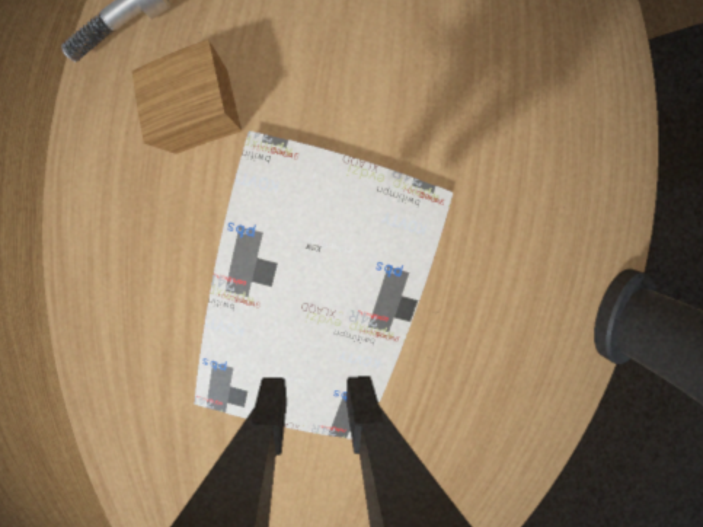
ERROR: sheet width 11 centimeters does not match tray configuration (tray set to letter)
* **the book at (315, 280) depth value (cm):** 18
